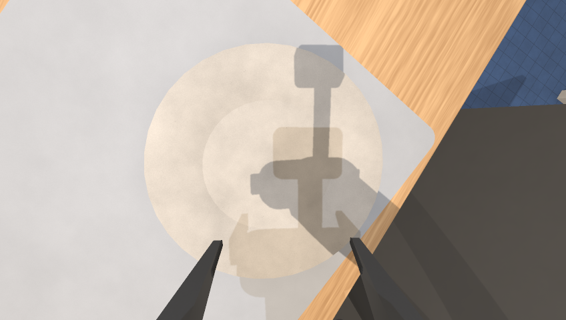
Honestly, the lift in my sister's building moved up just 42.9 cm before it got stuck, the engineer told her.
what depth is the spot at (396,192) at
28.8 cm
